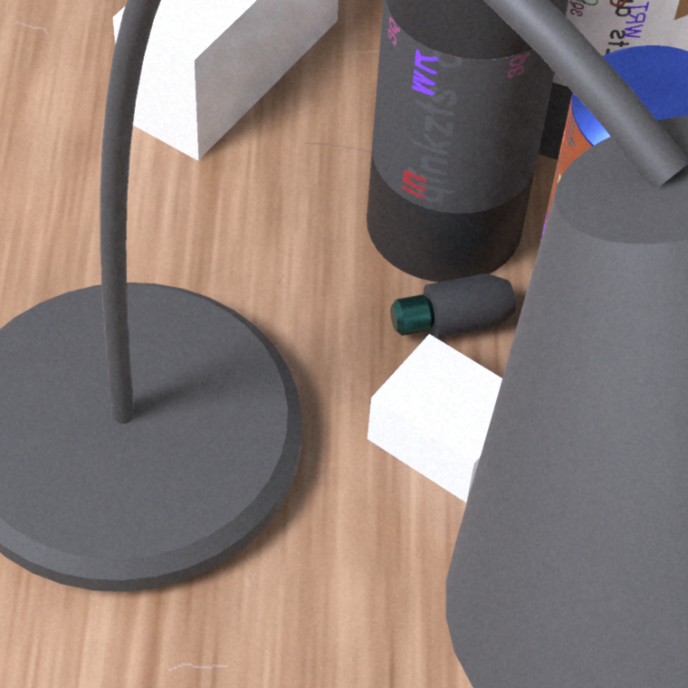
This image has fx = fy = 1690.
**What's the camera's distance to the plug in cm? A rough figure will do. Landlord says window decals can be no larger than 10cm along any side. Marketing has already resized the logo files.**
60cm from the camera.

